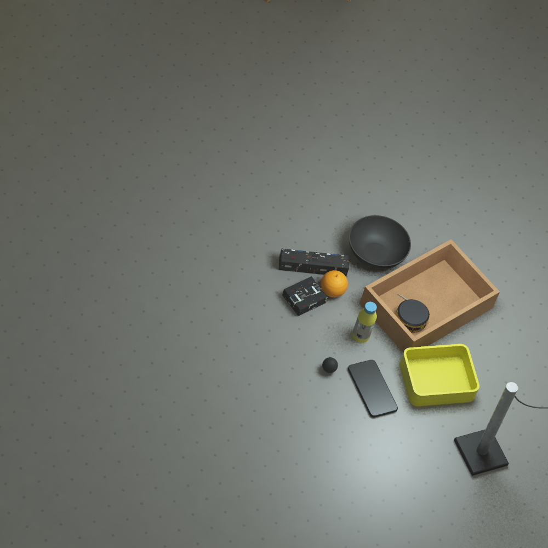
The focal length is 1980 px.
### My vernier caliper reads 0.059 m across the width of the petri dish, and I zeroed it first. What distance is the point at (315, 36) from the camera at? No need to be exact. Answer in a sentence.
That's 5.7 m.

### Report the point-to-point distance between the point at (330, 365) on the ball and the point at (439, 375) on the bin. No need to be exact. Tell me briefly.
approx 0.3 m

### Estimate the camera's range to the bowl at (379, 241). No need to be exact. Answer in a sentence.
The depth is 5.3 m.

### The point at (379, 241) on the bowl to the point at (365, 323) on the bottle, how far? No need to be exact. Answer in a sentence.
I'd say 0.3 m.

